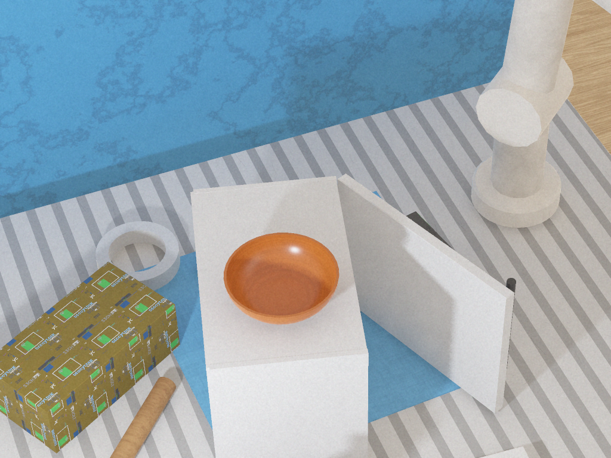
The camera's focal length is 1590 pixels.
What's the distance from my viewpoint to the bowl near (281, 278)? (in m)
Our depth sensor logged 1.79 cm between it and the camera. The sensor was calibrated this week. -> I think there's been a mix-up: it looks like 1.79 m, not 1.79 cm.
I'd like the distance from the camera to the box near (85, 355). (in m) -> 1.9 m
